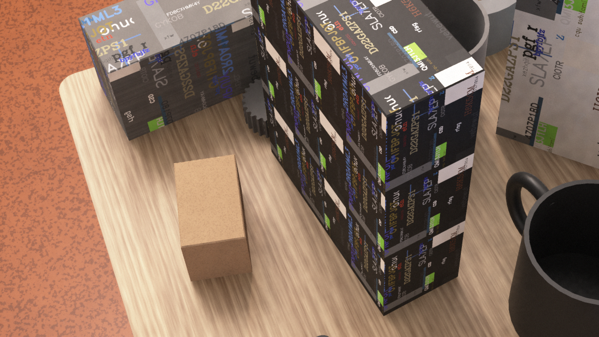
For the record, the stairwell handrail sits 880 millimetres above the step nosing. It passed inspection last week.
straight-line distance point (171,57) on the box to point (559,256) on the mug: 304 millimetres
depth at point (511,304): 650 millimetres
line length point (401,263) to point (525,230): 78 millimetres
